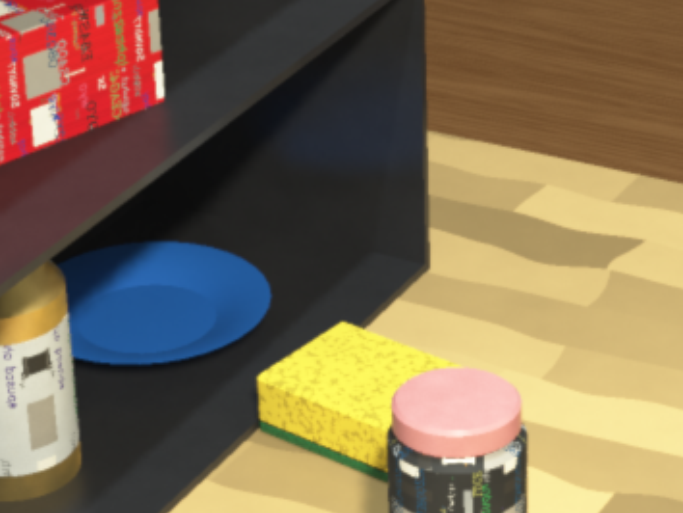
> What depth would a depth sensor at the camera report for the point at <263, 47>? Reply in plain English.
Roughly 1.46 m.
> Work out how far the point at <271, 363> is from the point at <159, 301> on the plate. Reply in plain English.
roughly 0.09 m
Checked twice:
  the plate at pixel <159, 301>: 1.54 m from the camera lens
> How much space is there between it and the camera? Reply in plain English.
The camera is 1.54 m from the plate at pixel <159, 301>.
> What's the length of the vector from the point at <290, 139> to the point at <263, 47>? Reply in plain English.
It comes to 0.18 m.
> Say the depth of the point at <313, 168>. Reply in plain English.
That's 1.59 m.
